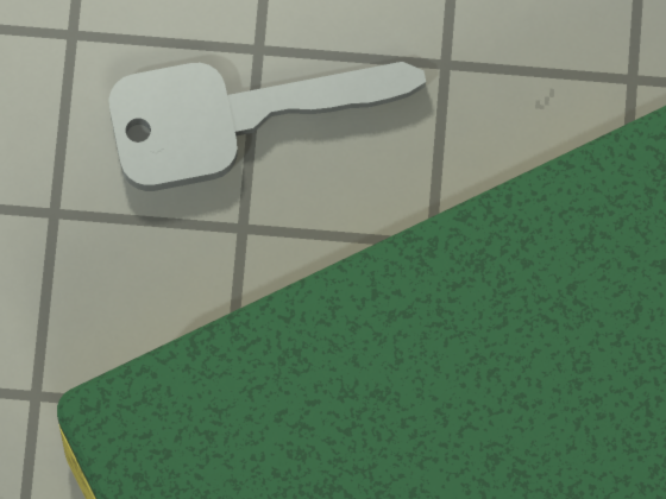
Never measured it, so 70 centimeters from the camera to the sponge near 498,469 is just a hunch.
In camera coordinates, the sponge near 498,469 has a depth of 66 centimeters.
